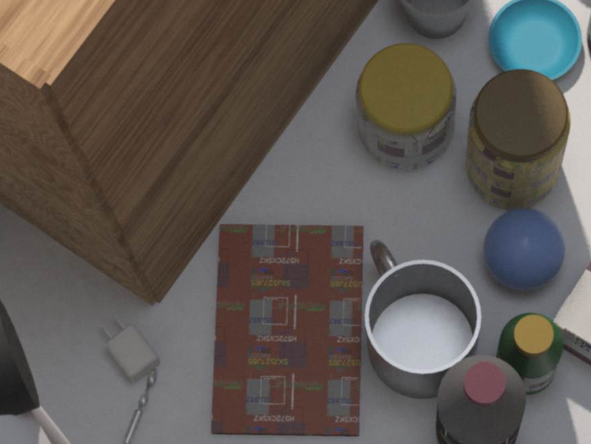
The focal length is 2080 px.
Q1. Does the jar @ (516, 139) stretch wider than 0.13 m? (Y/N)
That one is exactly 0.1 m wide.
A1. N

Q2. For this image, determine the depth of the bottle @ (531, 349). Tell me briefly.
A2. 2.05 m from the camera.

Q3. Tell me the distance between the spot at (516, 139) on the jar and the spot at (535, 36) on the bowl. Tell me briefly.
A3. Straight line: 0.25 m.

